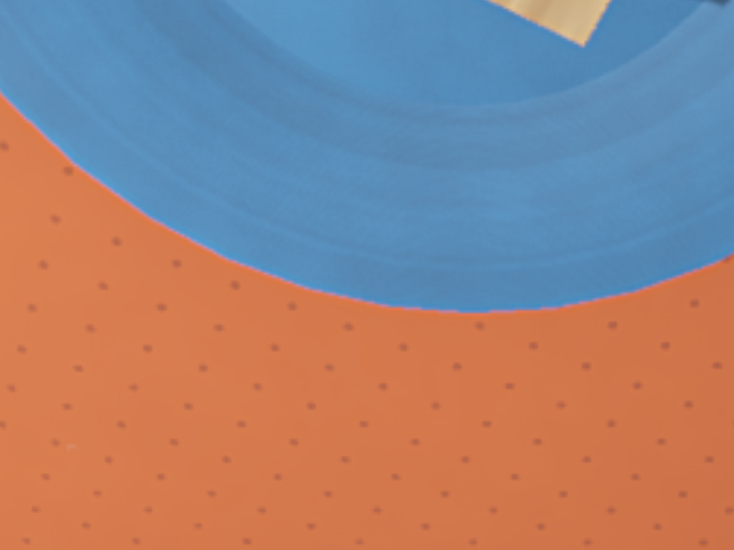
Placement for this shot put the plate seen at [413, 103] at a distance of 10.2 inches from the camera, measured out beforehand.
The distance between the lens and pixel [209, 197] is 10.5 inches.
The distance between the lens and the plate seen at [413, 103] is 10.2 inches.
